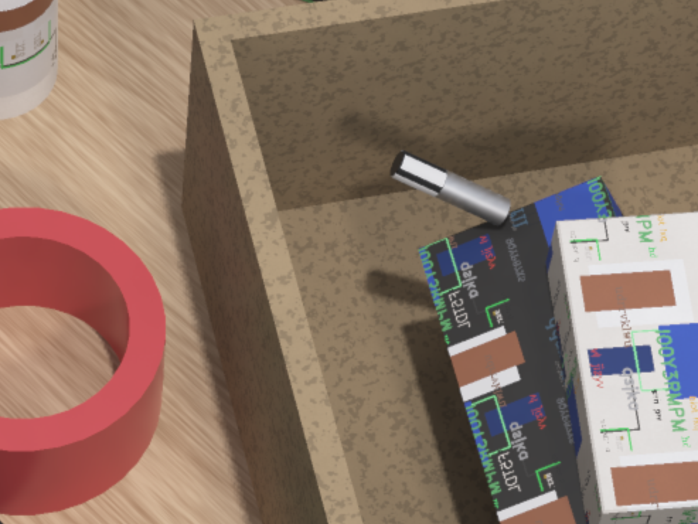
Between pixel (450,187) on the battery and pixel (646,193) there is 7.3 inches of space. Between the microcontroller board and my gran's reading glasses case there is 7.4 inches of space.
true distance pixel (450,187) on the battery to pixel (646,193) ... 7.3 inches
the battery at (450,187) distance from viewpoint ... 53.6 inches
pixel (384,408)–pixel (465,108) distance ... 5.8 inches
